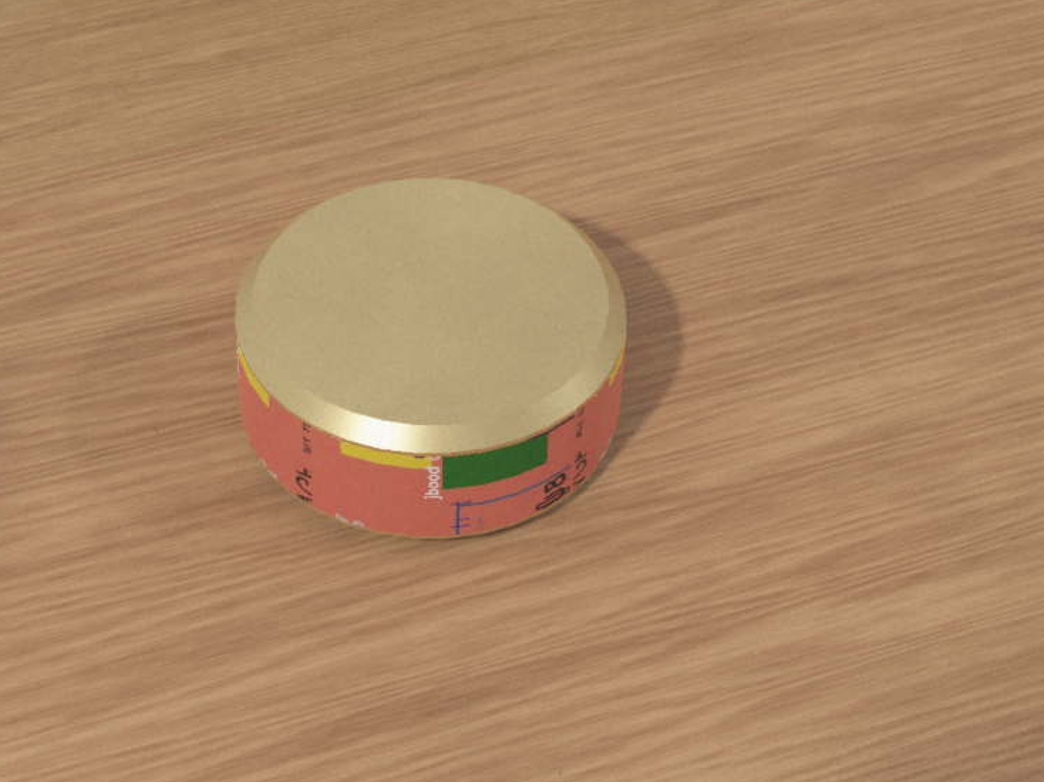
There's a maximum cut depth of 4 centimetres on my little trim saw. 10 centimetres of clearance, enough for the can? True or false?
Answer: True
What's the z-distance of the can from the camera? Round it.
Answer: Approx. 59 centimetres
